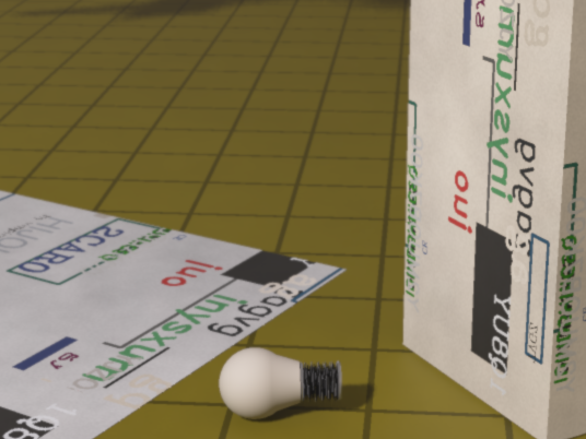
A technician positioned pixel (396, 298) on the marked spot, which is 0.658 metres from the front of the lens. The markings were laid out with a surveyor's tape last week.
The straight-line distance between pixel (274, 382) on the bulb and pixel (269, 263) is 0.174 metres.
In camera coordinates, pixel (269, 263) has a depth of 0.701 metres.
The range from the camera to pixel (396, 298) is 0.658 metres.
